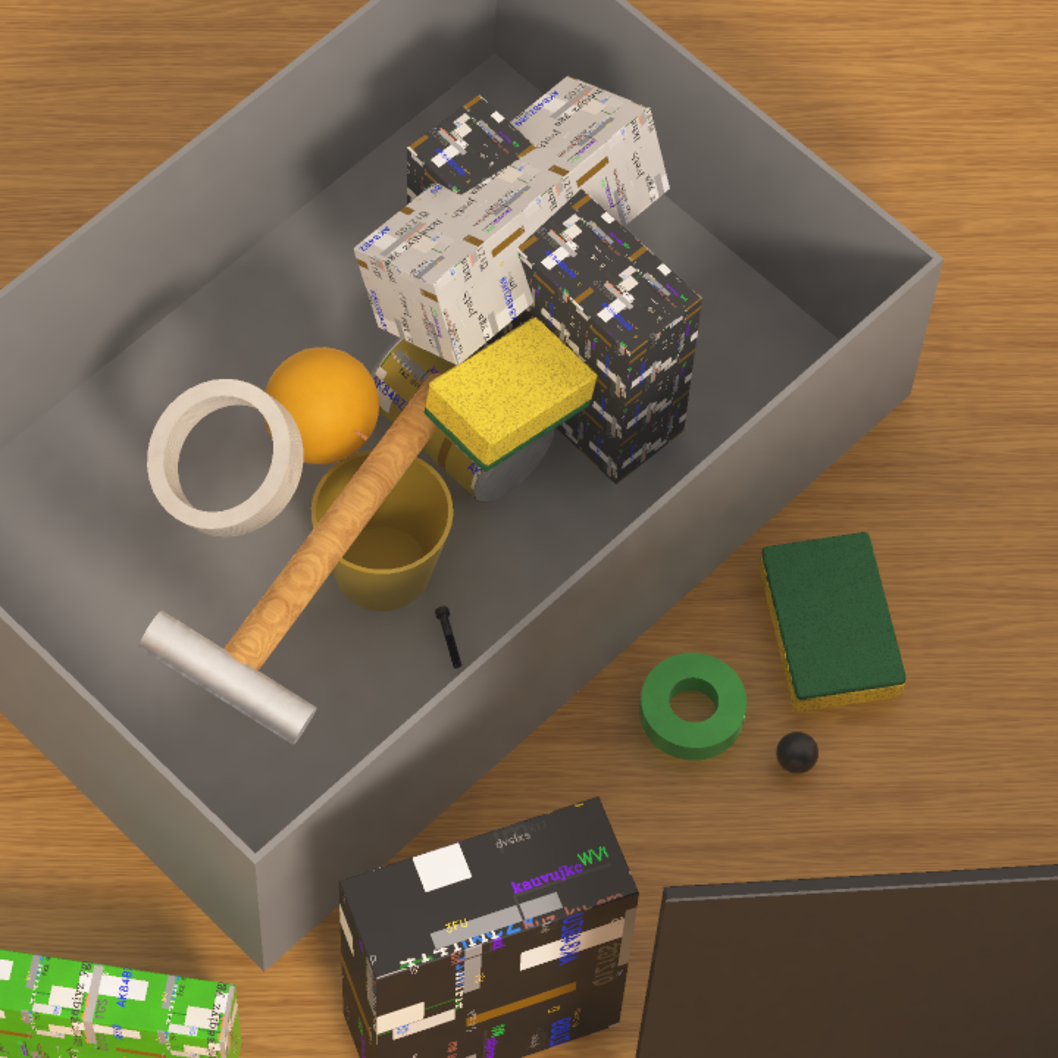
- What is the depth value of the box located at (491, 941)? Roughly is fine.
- 2.1 m
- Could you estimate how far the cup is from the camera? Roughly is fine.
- 2.4 m
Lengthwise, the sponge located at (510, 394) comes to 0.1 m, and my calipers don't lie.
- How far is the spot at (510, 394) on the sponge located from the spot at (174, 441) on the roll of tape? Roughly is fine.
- 0.2 m
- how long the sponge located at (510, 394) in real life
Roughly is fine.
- 0.1 m
